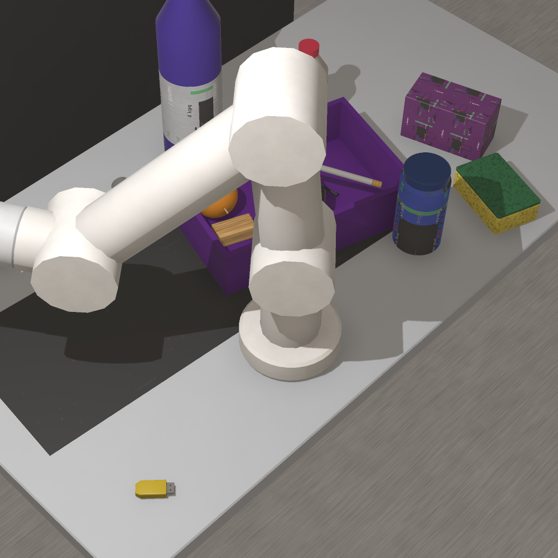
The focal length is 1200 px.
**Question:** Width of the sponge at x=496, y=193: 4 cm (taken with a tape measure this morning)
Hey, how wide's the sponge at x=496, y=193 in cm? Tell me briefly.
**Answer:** Based on your figure, 4 cm.

